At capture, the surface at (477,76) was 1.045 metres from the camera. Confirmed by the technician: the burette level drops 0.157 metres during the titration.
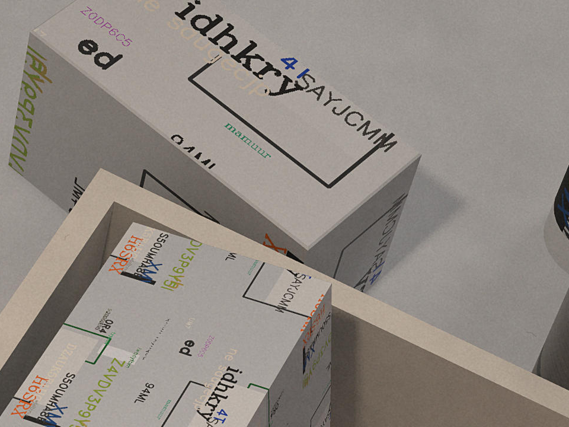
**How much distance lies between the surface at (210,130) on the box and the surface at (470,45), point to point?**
~0.183 metres

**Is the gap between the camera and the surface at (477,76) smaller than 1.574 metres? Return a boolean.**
True

